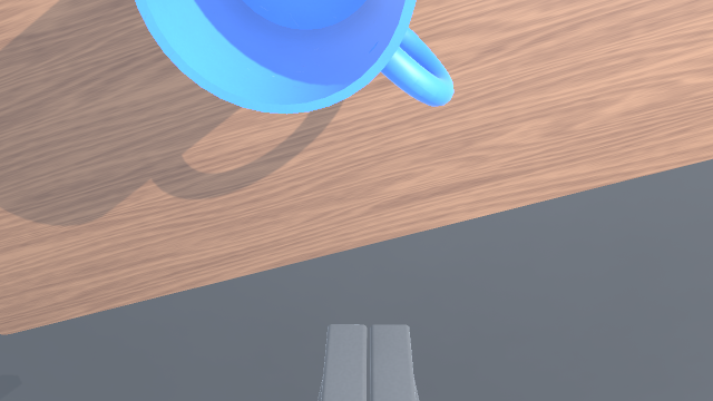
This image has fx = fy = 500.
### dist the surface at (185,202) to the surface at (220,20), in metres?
As the crow flies, the surface at (185,202) to the surface at (220,20) is 0.128 meters.

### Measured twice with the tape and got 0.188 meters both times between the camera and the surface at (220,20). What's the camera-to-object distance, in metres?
Seen from the camera, the surface at (220,20) lies at a depth of 0.188 meters.

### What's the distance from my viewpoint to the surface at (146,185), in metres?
The camera sees the surface at (146,185) at a depth of 0.279 meters.

